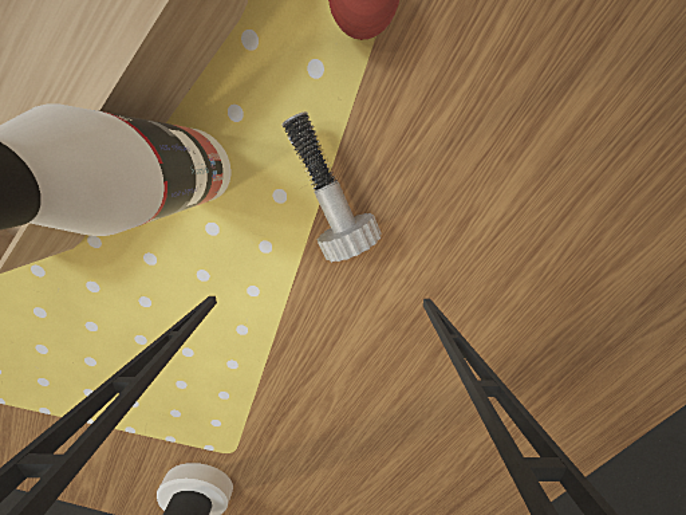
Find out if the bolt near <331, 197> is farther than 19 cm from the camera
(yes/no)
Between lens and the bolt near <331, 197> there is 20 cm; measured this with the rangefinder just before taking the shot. yes
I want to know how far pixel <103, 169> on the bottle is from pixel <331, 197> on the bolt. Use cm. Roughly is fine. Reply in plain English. Measured point to point, pixel <103, 169> on the bottle and pixel <331, 197> on the bolt are 13 cm apart.
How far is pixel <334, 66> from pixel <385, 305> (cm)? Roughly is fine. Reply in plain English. Measured in 3D, the distance from pixel <334, 66> to pixel <385, 305> is 22 cm.
